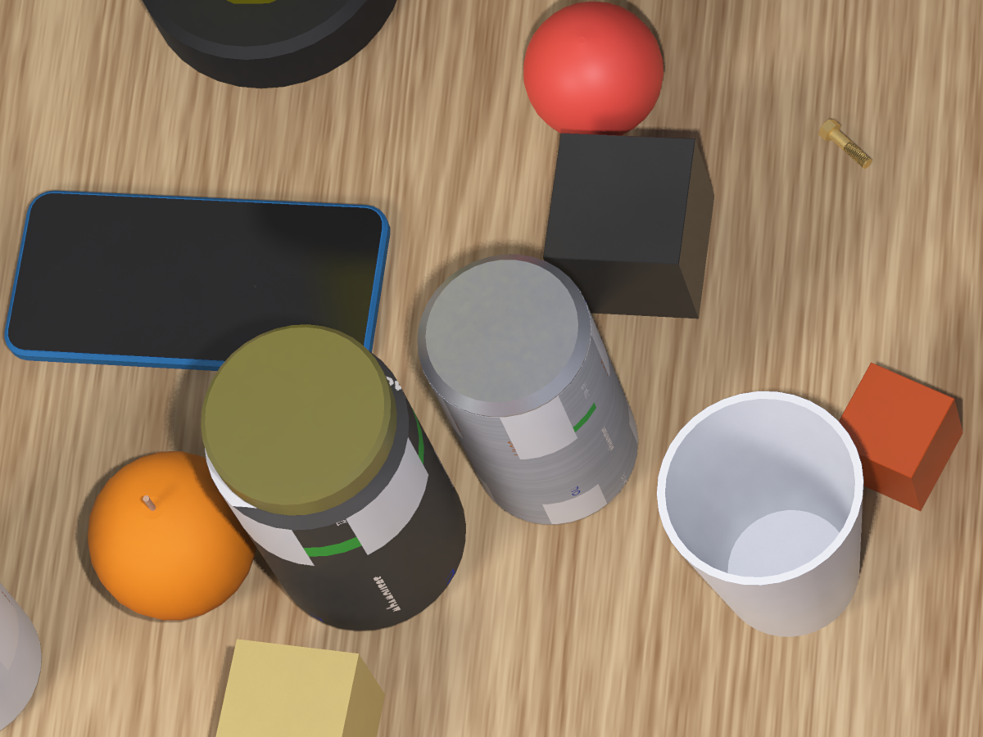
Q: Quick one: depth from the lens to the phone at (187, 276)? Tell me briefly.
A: 1.86 m or so.
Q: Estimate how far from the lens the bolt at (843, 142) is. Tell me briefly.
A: 1.83 m, roughly.
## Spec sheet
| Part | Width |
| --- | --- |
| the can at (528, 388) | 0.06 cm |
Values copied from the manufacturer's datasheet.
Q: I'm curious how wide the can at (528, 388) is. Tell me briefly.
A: That 0.06 cm doesn't fit this picture. I'd estimate 0.06 m.
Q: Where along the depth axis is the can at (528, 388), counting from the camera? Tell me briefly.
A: It's 1.69 m away.
